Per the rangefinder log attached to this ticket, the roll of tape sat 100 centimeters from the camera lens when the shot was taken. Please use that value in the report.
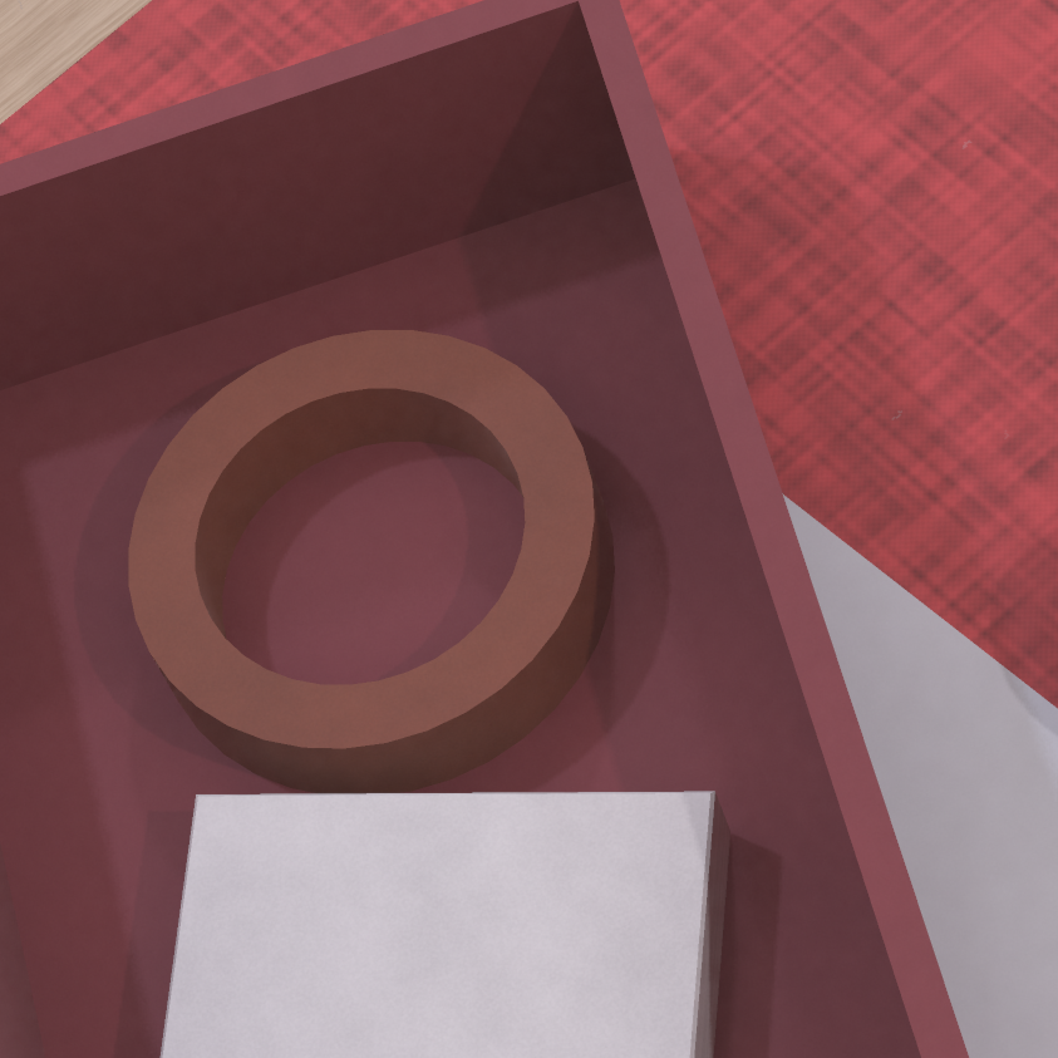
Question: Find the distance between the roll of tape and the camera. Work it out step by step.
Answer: Distance ≈ 100.0 cm, as given
Answer: 100.0 cm
